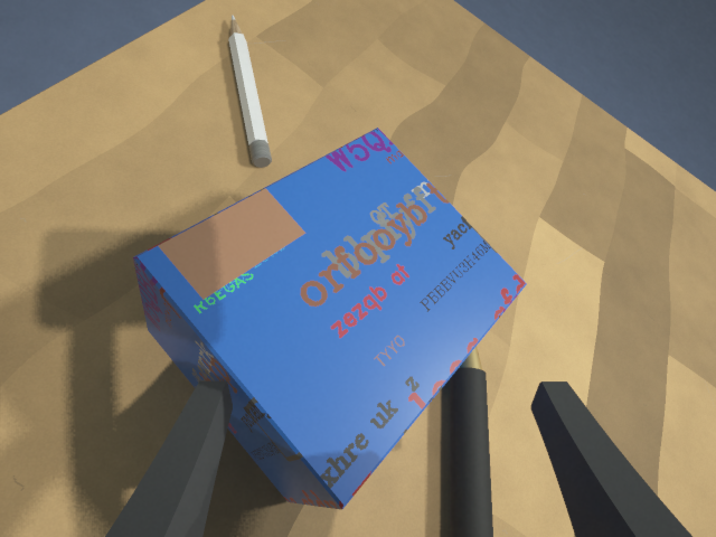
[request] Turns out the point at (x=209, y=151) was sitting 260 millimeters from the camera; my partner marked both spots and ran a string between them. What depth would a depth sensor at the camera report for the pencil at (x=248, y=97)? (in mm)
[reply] 275 millimeters from the camera.
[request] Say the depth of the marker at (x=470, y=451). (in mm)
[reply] It's 214 millimeters away.
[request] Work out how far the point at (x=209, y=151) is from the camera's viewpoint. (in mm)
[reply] From what you told me, 260 millimeters.
